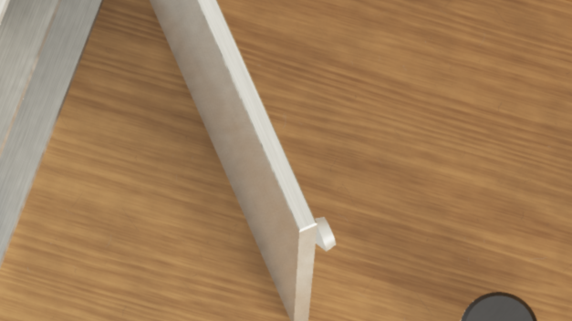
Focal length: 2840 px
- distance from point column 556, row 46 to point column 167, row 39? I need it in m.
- around 0.35 meters
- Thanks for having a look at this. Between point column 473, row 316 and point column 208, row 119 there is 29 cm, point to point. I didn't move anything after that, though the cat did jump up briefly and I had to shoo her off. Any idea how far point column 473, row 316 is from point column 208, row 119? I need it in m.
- 0.29 meters
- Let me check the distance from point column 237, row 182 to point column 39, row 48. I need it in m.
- around 0.23 meters
